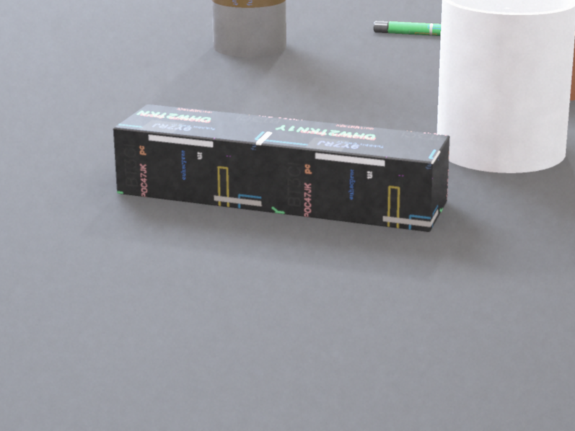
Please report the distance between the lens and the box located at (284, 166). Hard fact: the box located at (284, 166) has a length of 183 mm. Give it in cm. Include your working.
Physical span = 18.3 cm (as stated)
Opposite edges: (114, 150), (447, 184)
Span in pixels = sqrt((447 - 114)**2 + (184 - 150)**2) = 335 px
Focal length ~ 1240 px
Depth = focal length * physical span / span in pixels = 1240 * 18.3 / 335 = 67.7 cm
